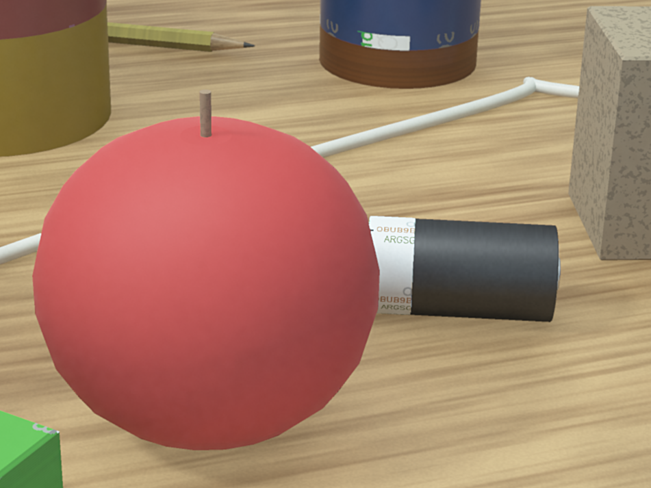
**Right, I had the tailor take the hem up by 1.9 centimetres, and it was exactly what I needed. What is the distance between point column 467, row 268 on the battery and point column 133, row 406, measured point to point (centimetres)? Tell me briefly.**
approx 10.9 centimetres

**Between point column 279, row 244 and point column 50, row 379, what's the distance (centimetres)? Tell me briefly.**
Straight line: 9.2 centimetres.

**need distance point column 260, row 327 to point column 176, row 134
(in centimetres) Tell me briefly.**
Around 4.9 centimetres.

